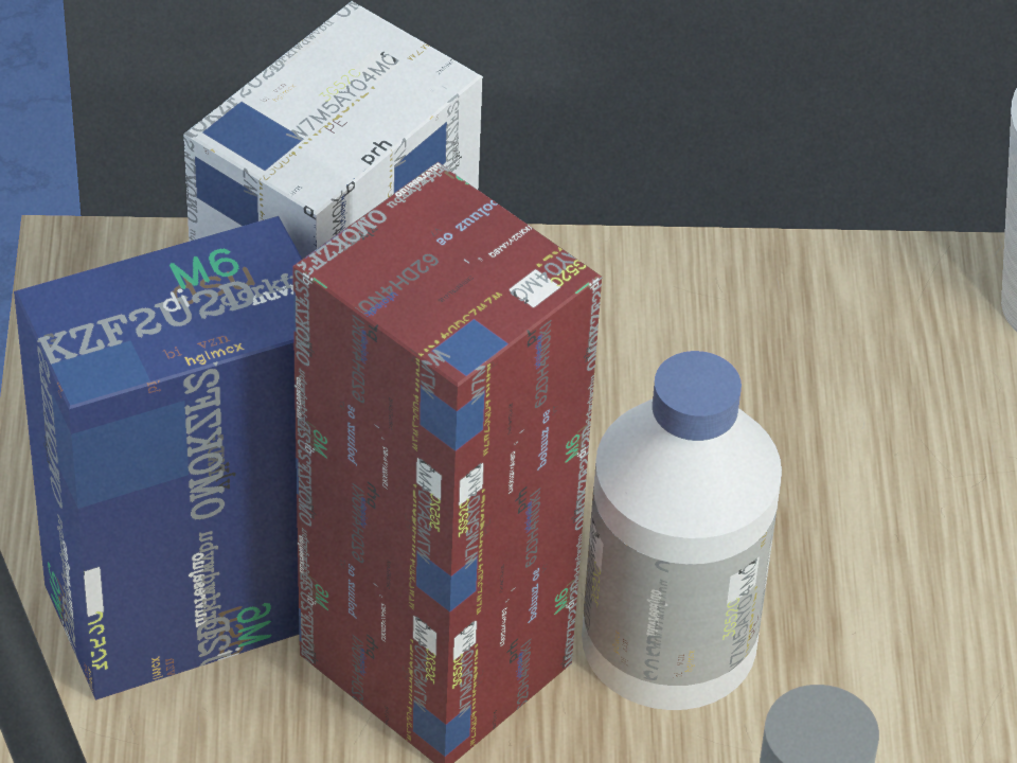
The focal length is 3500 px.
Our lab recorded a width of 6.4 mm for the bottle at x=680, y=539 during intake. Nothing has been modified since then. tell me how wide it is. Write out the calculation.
6.4 mm can't be right, so I'll go by the picture.
Depth ~ 124.2 cm
Edges: (592, 521), (771, 539)
Span in pixels = sqrt((771 - 592)**2 + (539 - 521)**2) = 180 px
Real span = depth * span in pixels / focal length = 124.2 * 180 / 3500 = 6.4 cm
